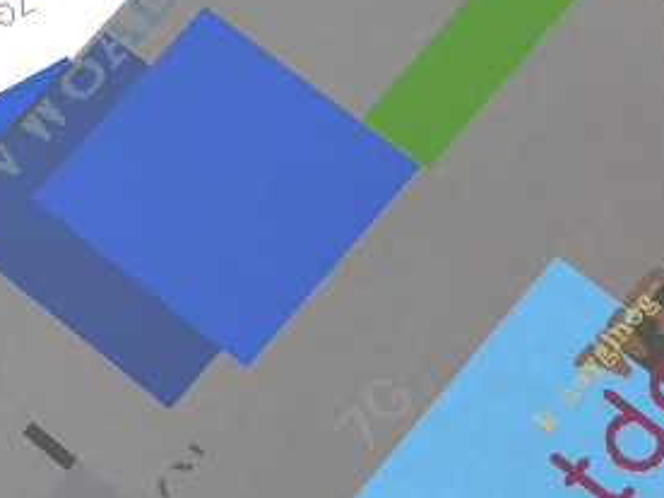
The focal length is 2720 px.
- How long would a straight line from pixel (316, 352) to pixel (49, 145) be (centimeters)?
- approximately 2 cm
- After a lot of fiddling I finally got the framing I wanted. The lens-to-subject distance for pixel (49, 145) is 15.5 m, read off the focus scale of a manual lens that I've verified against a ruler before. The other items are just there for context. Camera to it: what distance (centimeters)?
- It looks closer to 15.5 cm, so I'd double-check that 15.5 m.
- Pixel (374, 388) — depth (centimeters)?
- approximately 14.8 cm
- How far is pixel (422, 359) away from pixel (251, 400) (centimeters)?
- approximately 1 cm
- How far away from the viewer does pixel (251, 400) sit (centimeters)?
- approximately 14.8 cm
